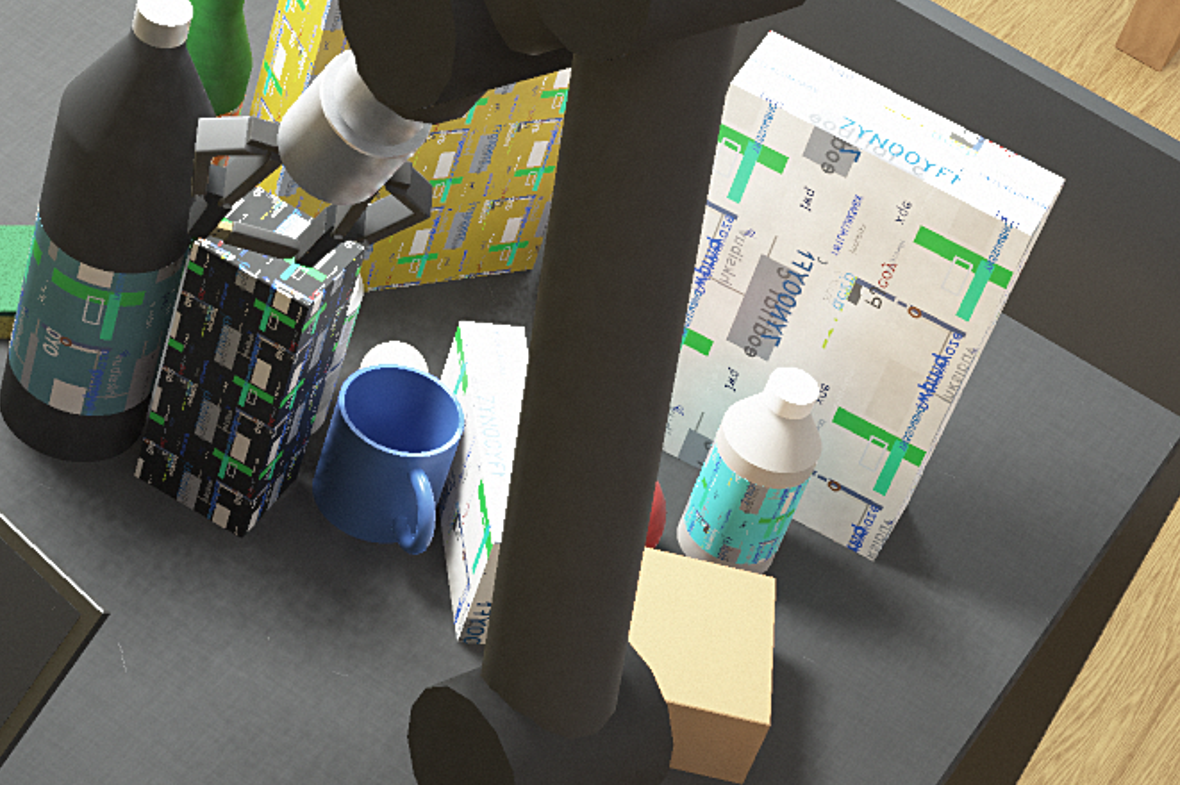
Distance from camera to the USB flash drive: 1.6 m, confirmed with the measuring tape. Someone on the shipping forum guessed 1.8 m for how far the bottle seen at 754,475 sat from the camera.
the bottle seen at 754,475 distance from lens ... 2.1 m.
